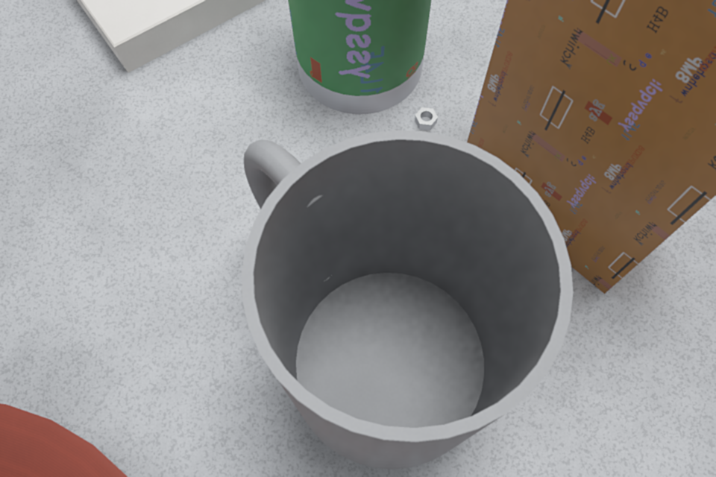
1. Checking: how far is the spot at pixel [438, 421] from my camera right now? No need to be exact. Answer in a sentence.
That's 0.24 metres.
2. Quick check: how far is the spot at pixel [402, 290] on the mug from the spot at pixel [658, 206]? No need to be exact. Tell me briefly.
0.11 metres or so.
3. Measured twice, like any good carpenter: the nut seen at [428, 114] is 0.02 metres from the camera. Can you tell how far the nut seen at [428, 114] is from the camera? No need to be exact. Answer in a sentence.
Roughly 0.3 metres. The 0.02 metres figure must have the wrong number or unit.
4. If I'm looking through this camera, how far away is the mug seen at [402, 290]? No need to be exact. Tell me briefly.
Somewhere near 0.26 metres.
